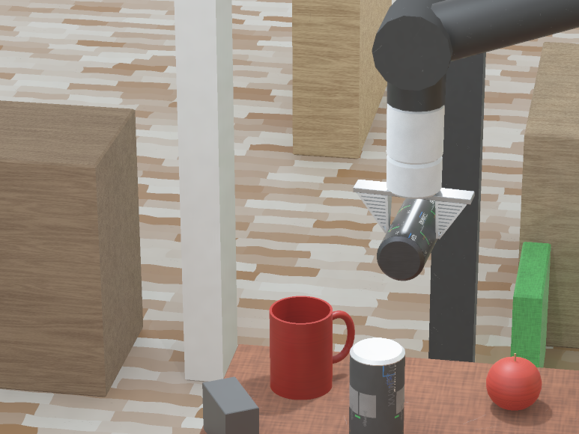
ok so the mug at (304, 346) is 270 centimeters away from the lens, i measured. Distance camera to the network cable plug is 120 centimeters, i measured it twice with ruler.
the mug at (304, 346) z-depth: 270 centimeters.
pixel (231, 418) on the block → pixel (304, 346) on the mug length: 18 centimeters.
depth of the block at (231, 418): 257 centimeters.
